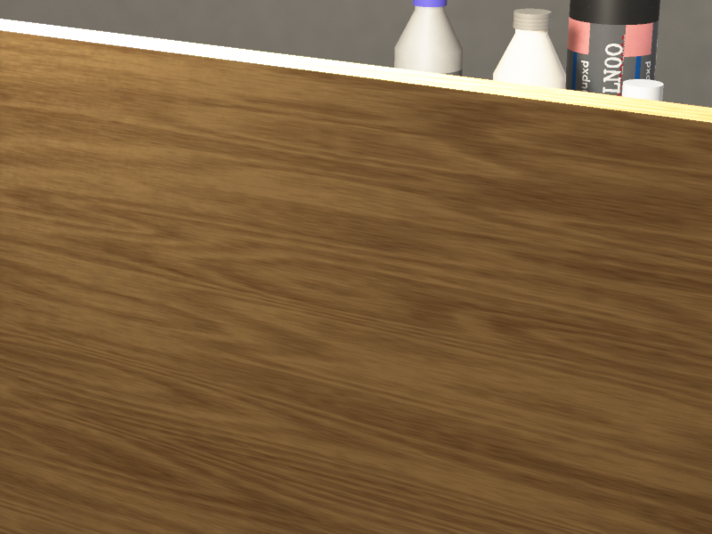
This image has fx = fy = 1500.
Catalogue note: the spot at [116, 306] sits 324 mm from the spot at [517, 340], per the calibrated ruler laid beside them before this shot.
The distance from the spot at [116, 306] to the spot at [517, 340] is 324 mm.
